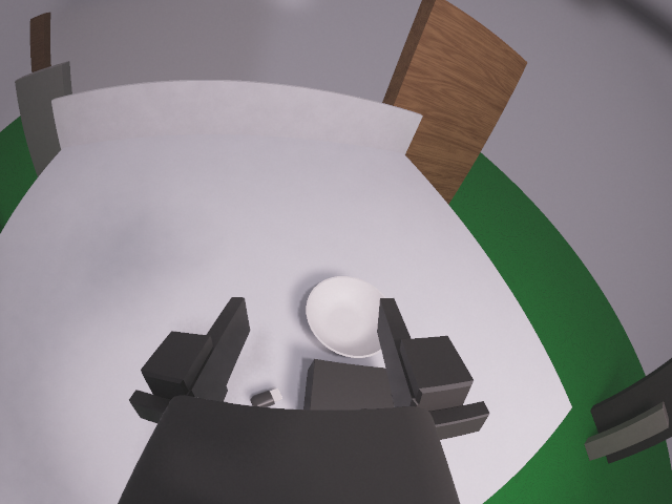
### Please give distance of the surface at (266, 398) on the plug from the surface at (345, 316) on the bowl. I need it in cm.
Around 19.6 cm.

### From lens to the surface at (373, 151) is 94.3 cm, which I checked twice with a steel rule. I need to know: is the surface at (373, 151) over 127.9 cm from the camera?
No.

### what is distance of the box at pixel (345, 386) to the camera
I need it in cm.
Depth: 30 cm.

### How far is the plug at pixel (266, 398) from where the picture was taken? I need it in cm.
That's 29.1 cm.

